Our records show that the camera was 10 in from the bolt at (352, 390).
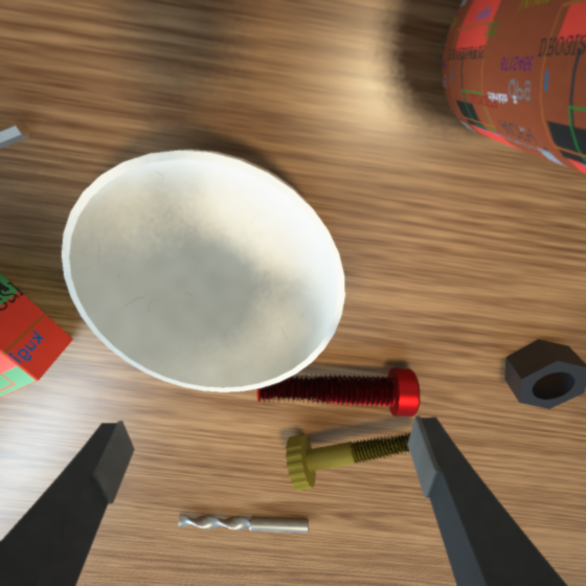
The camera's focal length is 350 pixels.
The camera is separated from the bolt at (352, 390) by 10 in.
